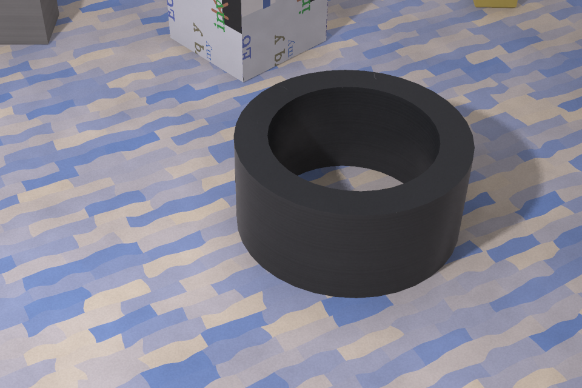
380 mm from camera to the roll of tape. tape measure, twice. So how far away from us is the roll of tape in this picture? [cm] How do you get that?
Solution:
Distance from the camera = 38.0 cm (given)
Answer: 38.0 cm
